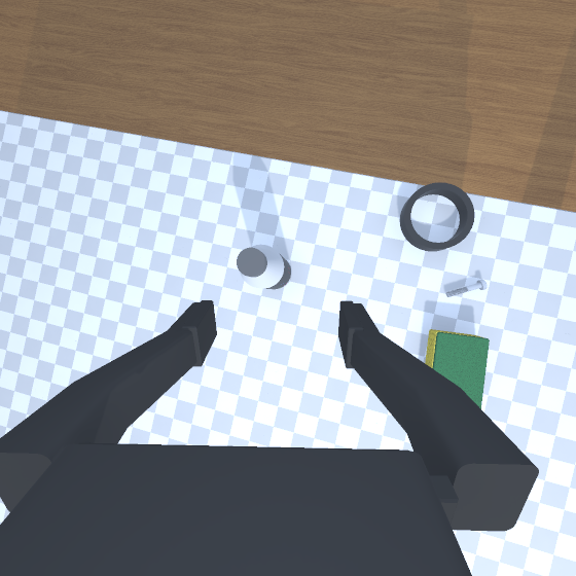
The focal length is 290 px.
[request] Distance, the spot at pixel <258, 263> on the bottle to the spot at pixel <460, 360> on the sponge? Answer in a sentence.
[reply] I'd say 30.5 cm.
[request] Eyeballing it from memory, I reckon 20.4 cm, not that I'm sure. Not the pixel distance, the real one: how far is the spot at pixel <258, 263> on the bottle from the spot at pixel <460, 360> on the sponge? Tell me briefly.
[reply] About 30.5 cm apart.
